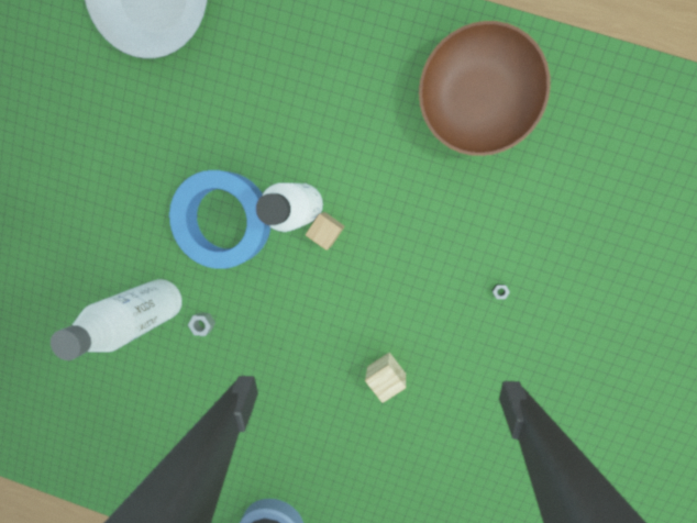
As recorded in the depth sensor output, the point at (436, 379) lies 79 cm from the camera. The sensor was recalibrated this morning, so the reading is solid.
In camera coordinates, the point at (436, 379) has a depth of 79 cm.
